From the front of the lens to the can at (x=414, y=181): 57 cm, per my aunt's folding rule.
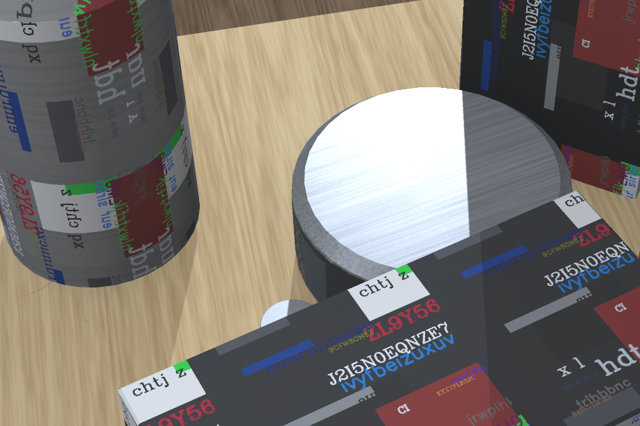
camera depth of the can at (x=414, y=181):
57 cm
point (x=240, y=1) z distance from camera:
260.2 cm
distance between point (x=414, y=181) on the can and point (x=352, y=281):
4.9 cm
